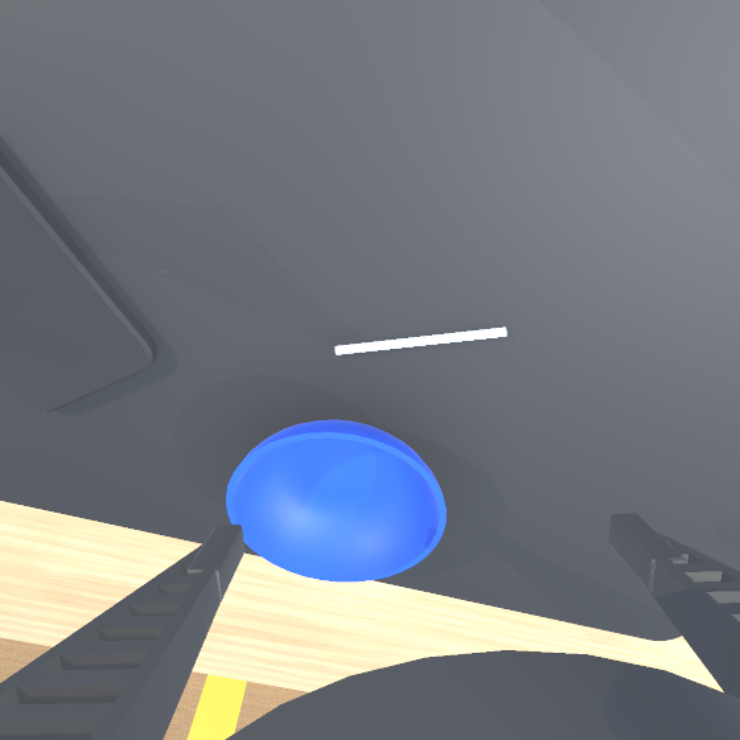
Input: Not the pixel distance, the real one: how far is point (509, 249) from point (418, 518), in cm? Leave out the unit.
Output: 13.1
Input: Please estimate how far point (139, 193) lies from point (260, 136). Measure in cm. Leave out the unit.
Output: 4.9
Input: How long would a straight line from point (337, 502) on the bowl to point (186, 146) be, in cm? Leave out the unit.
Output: 17.2
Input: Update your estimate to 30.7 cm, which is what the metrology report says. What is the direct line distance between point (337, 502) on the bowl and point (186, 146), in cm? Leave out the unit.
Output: 30.7
